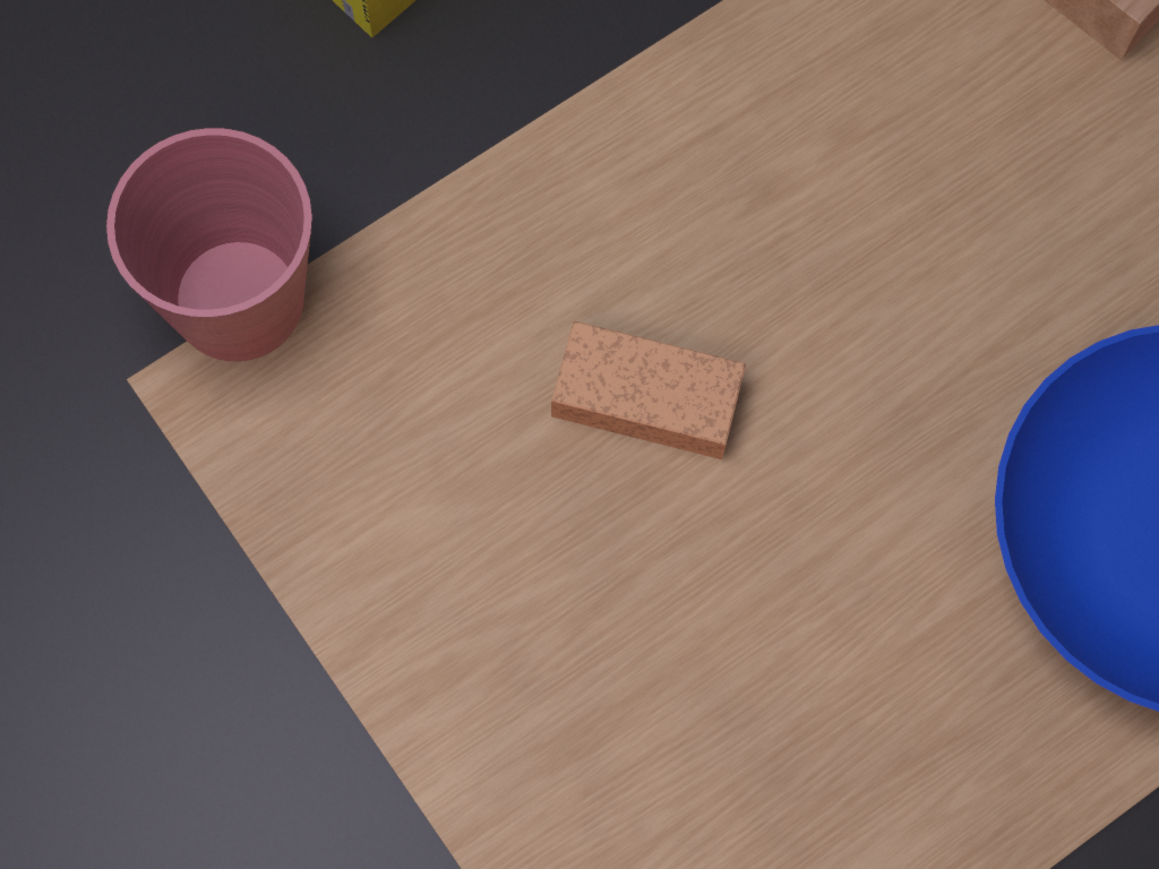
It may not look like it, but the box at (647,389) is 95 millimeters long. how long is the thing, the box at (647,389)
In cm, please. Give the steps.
Physical size ≈ 9.5 cm (as stated)
No estimate is needed, so the answer is 9.5 cm.
